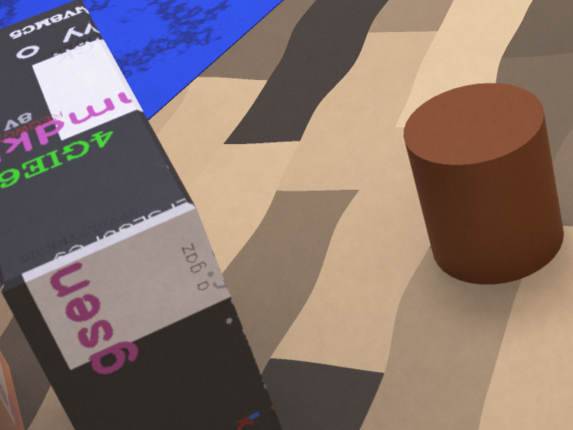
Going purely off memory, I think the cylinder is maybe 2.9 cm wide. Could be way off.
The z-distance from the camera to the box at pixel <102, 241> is 14 cm.
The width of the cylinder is 2.6 cm.
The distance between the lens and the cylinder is 21.2 cm.
